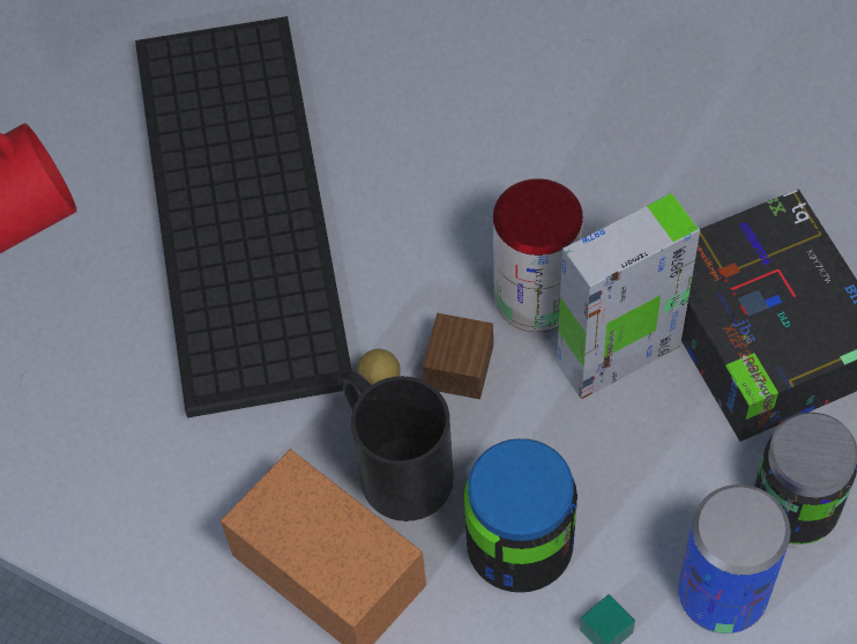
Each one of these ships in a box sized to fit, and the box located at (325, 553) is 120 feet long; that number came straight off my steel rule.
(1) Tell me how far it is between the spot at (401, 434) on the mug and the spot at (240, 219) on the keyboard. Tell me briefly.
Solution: It comes to 0.8 feet.
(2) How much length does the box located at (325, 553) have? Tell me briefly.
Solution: 120 feet can't be right. It looks like about 0.5 feet.
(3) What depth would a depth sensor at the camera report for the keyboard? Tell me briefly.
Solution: About 4.9 feet from the camera.
